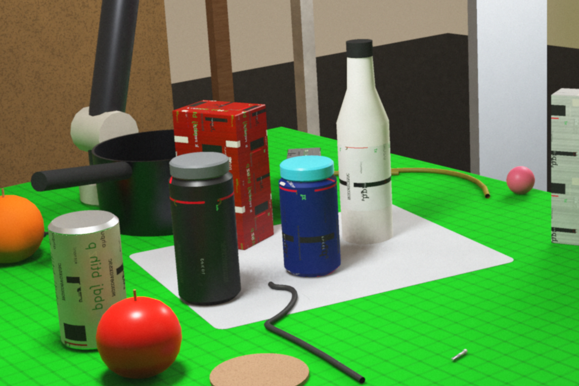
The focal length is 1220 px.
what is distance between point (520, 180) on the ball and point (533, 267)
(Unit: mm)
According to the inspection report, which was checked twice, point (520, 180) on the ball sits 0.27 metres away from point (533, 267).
270 millimetres

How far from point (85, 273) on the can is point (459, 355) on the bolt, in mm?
353 millimetres

